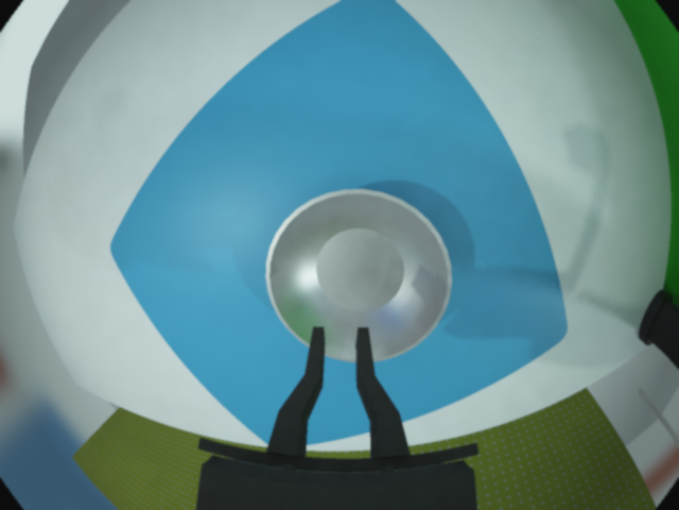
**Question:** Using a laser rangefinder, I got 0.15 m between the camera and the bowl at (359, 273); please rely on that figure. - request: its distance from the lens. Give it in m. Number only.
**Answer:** 0.15

